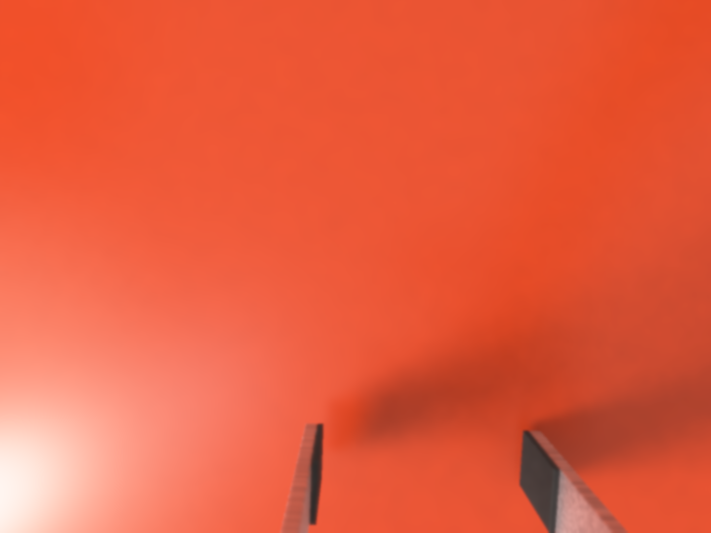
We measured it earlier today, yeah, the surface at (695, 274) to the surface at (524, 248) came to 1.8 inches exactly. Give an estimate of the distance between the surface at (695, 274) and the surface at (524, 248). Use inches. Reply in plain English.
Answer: The answer is 1.8 inches.
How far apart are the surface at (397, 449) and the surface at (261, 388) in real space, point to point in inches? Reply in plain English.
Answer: Straight line: 1.8 inches.
